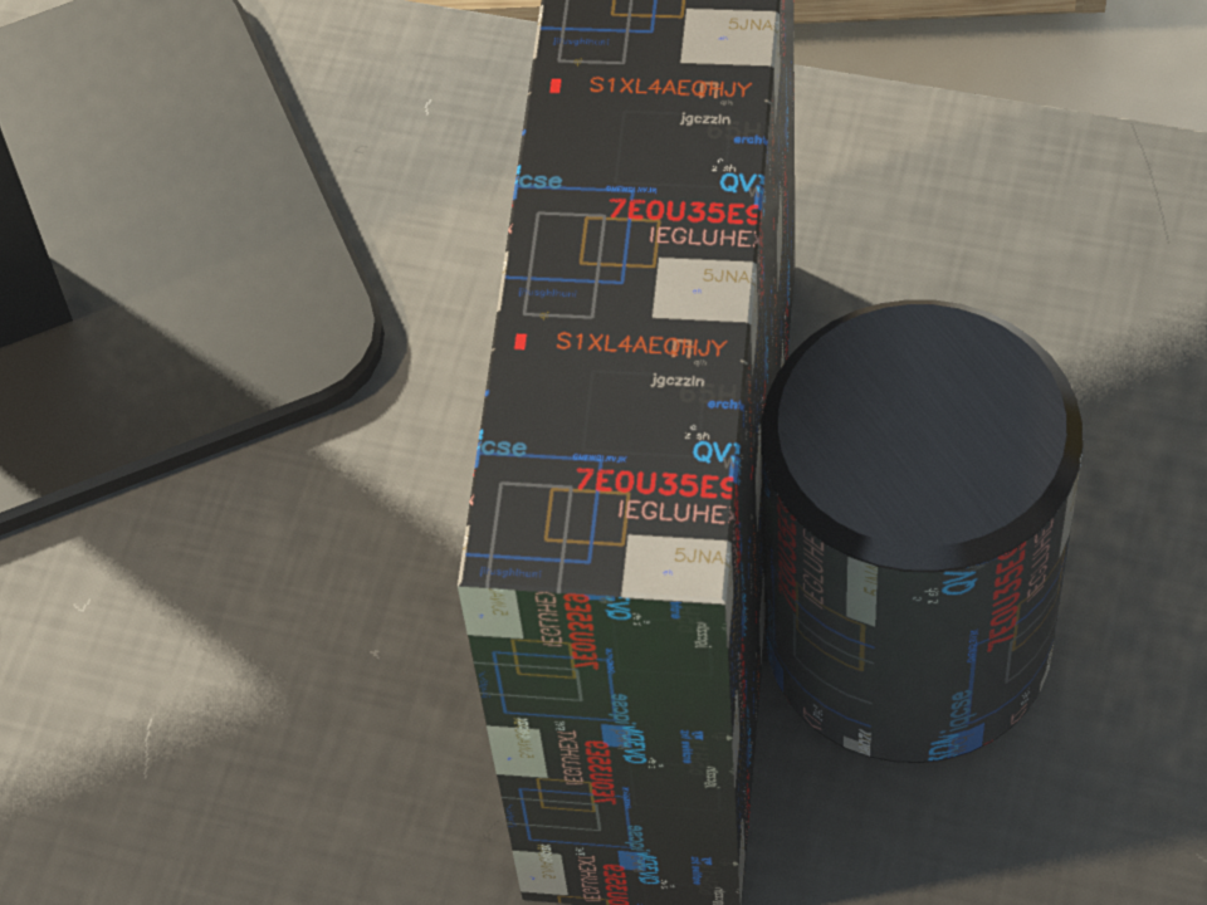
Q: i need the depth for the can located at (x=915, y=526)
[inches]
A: 26.8 inches.
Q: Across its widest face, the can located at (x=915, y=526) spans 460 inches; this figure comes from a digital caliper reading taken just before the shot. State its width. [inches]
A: It looks closer to 2.8 inches, so I'd double-check that 460 inches.
